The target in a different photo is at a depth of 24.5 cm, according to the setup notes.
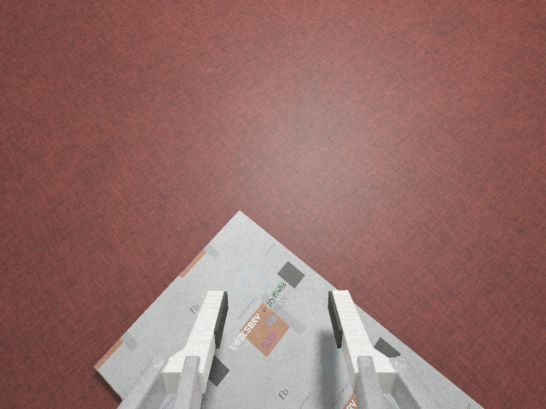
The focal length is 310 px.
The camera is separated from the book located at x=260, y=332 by 20.7 cm.
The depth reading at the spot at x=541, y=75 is 29.6 cm.
